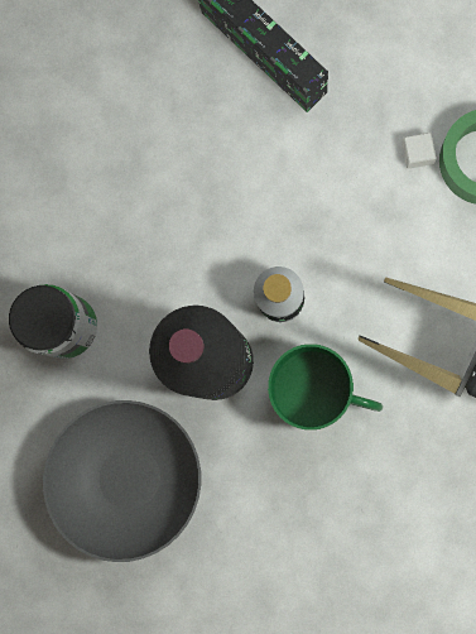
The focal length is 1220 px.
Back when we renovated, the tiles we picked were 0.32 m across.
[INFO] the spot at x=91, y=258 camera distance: 1.45 m
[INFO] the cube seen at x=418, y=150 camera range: 1.4 m
